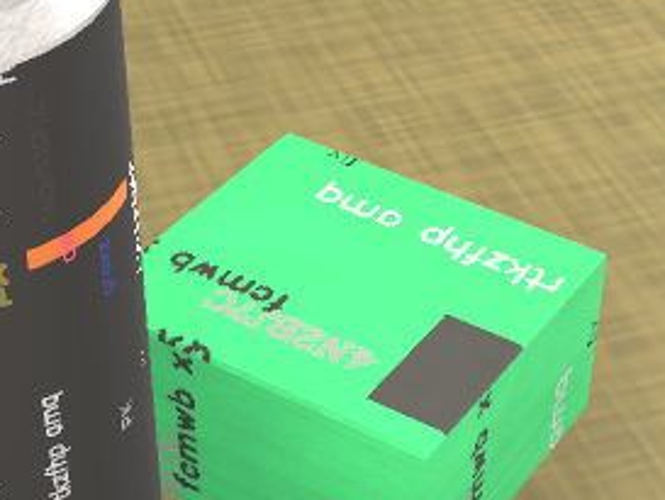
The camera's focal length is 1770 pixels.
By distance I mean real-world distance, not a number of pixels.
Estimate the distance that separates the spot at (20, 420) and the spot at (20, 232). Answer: 3.2cm.
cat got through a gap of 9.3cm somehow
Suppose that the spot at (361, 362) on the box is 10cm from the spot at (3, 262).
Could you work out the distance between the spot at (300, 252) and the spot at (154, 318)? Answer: 3.6cm.
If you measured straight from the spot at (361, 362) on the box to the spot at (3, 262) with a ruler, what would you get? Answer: 10cm.
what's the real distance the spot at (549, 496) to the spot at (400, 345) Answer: 5.6cm.
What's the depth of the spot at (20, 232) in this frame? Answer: 25.8cm.
